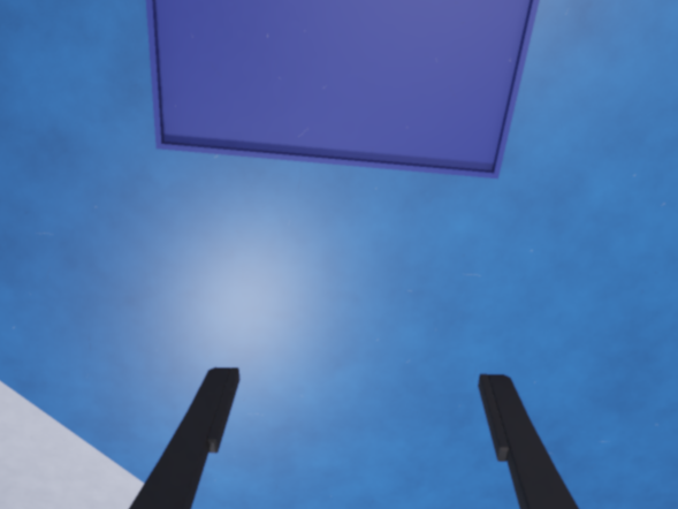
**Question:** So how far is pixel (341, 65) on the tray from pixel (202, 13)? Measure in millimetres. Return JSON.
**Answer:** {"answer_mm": 99}

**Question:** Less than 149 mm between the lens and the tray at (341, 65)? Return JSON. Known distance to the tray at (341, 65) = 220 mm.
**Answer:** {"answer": false}

